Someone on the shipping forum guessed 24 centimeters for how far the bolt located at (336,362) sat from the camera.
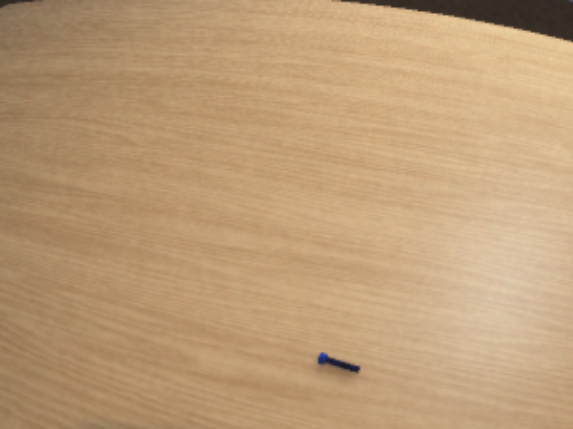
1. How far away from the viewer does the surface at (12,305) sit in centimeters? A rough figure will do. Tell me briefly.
Its depth is about 21 centimeters.
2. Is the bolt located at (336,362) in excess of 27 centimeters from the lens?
No
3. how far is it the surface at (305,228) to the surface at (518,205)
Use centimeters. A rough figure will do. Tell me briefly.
About 12 centimeters, straight-line.
